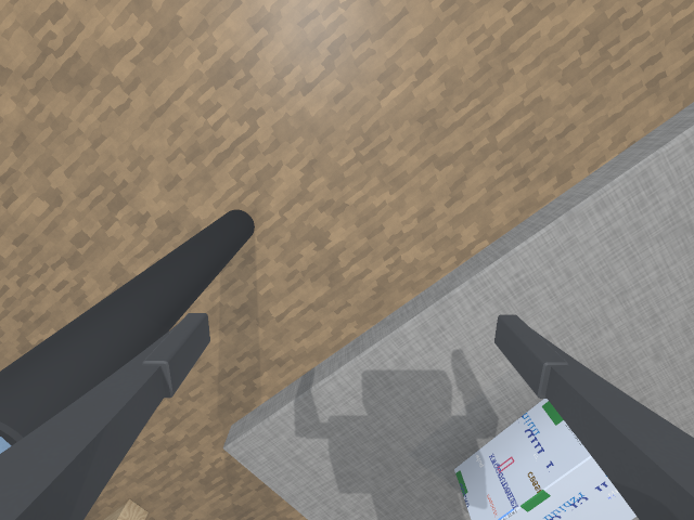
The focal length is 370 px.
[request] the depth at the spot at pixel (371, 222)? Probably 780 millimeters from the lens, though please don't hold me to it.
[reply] Depth: 1005 millimeters.
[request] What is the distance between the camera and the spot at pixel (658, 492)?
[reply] Looks like 66 millimeters.
